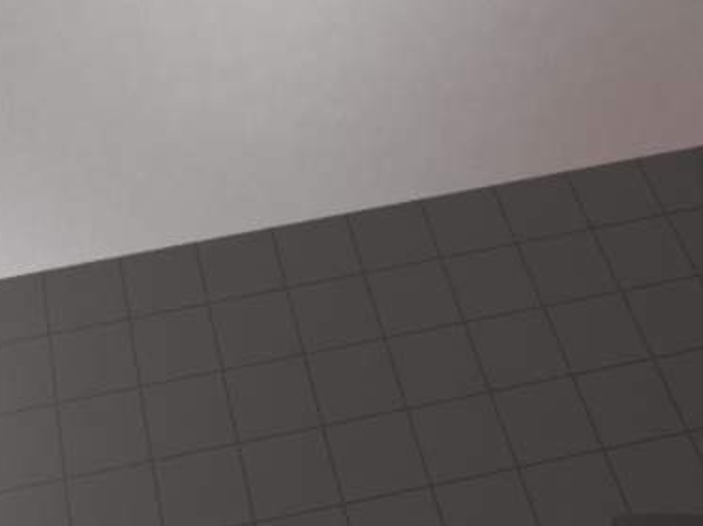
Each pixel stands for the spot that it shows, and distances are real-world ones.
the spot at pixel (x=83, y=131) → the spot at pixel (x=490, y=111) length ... 47 cm.
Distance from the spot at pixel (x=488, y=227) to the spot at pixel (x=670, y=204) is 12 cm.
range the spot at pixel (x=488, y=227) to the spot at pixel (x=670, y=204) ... 12 cm.
